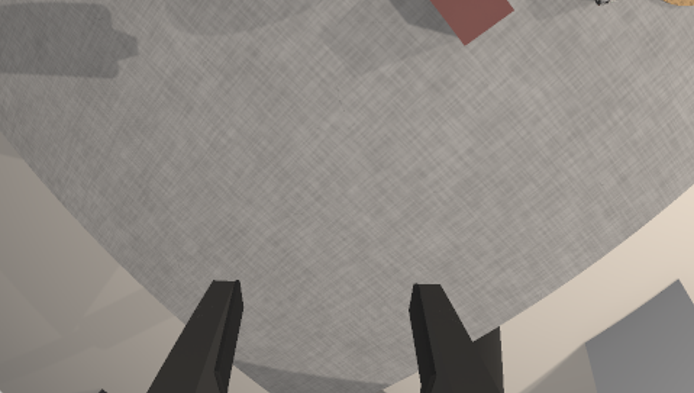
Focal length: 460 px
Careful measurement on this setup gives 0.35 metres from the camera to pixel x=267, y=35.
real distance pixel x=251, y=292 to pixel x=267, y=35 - 0.27 metres
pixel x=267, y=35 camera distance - 0.35 metres
